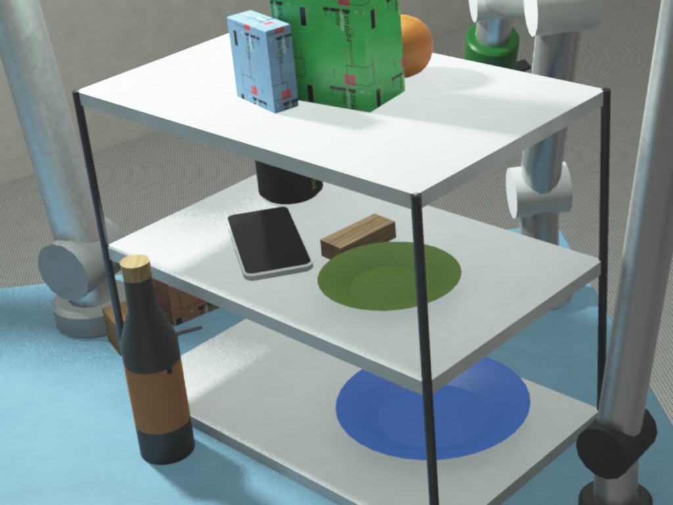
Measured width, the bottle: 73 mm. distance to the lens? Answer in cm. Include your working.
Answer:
Real size: about 7.3 cm, as given
Edge pixels: (124, 364), (180, 354)
Size in pixels = sqrt((180 - 124)^2 + (364 - 354)^2) = 57 px
Focal length: about 1270 px
Distance from the camera = focal length * real size / size in pixels = 1270 * 7.3 / 57 = 162.6 cm
